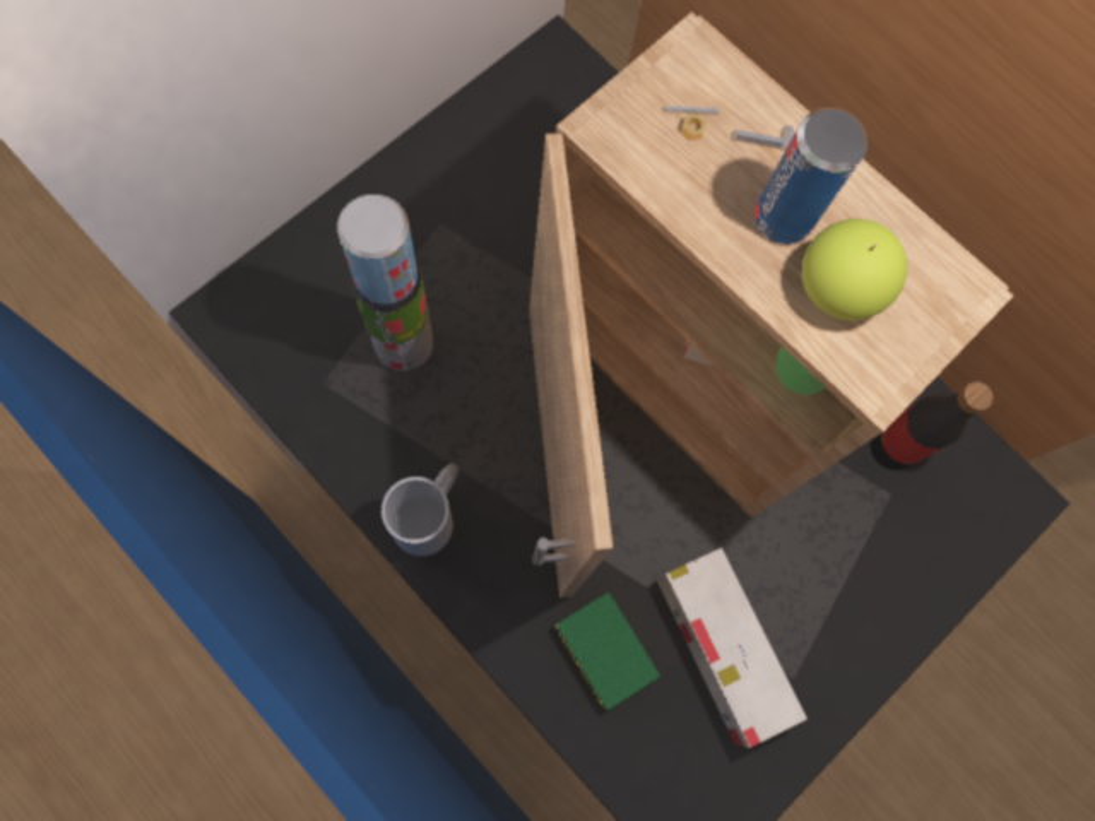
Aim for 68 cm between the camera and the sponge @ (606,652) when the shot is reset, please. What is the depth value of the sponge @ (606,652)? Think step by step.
Real size: about 7.3 cm
Edge pixels: (580, 668), (634, 634)
Apparent size = sqrt((634 - 580)^2 + (668 - 634)^2) = 64 px
Focal length: about 1000 px
Distance = focal length * real size / apparent size = 1000 * 7.3 / 64 = 114.1 cm
